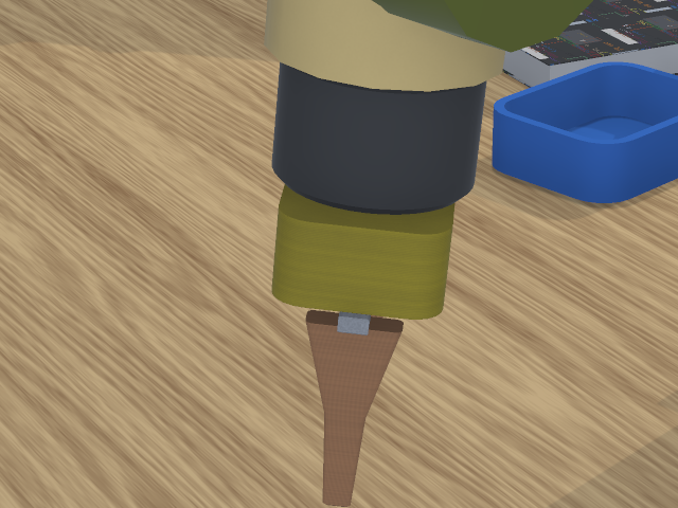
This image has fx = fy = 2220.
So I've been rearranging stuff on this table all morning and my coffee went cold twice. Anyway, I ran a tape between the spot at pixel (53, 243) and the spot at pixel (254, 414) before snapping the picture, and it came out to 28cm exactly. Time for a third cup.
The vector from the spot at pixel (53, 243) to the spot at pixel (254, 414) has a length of 28cm.
